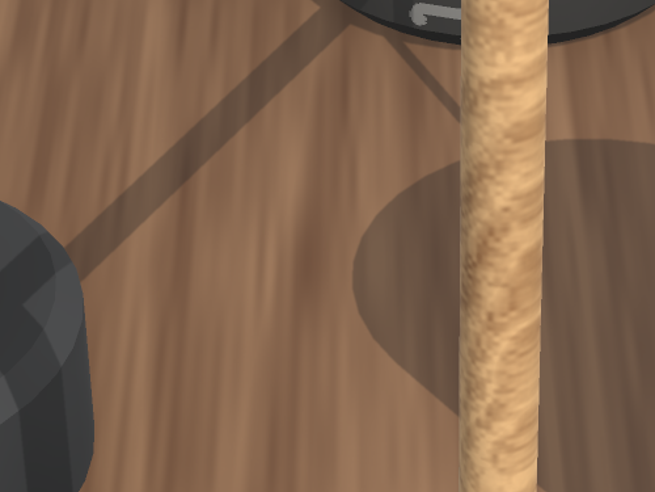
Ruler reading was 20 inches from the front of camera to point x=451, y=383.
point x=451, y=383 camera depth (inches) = 20
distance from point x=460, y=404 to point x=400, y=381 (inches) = 7
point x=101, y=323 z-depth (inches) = 21
